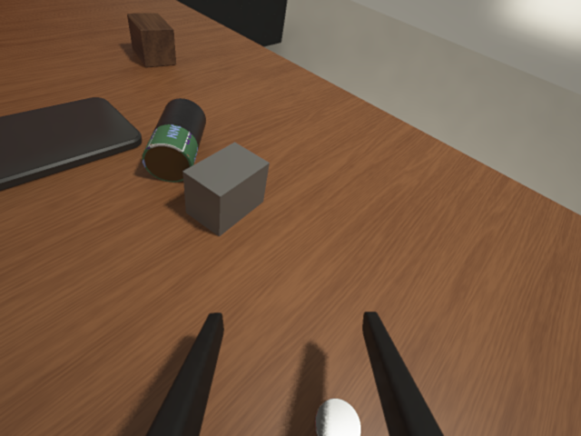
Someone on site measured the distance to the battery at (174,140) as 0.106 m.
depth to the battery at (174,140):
0.106 m
